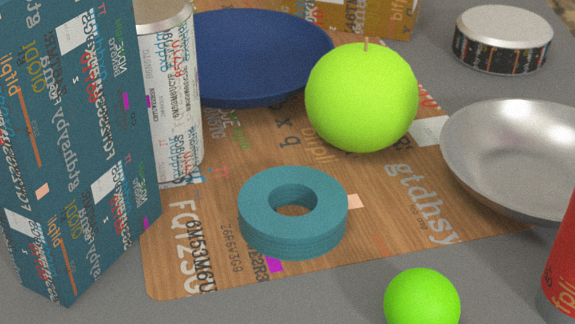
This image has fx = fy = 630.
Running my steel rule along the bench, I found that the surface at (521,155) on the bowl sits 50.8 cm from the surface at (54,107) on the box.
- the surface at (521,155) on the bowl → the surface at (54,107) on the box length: 50.8 cm
